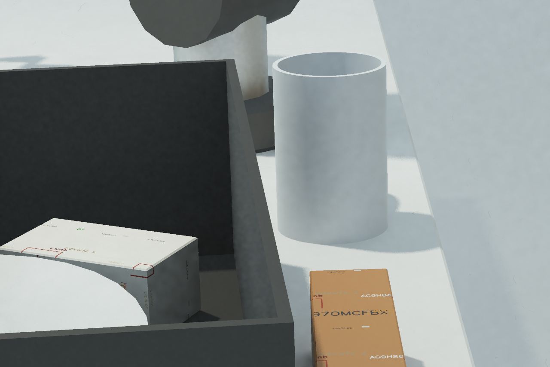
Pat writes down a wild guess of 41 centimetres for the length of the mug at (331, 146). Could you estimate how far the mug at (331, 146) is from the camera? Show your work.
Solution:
True size ~ 12.4 cm
Edges: (328, 51), (333, 244)
Apparent size = sqrt((333 - 328)**2 + (244 - 51)**2) = 193 px
Focal length ~ 1580 px
Depth = focal length * true size / apparent size = 1580 * 12.4 / 193 = 101.5 cm
